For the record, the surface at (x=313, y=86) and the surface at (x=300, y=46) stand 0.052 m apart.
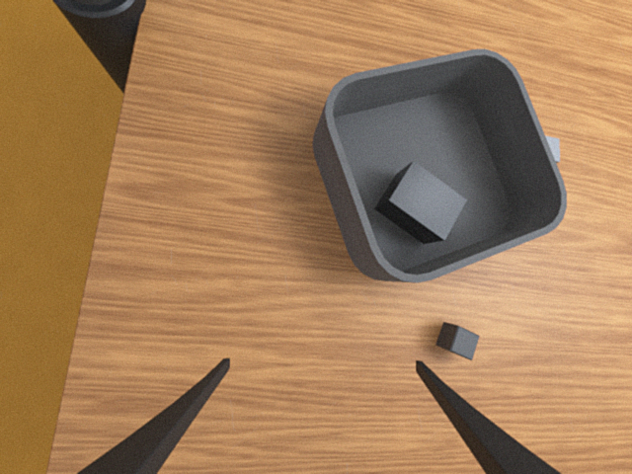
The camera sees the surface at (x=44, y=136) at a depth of 0.855 m.
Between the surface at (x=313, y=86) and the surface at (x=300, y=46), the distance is 0.052 m.
